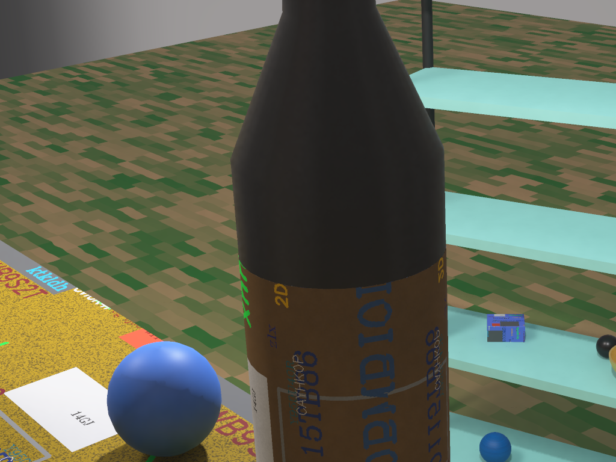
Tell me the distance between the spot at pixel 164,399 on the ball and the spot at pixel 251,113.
20 cm
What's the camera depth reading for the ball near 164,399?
55.3 cm
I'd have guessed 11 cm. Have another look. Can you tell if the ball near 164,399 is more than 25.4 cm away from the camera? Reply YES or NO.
YES
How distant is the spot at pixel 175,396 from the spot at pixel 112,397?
3.4 cm
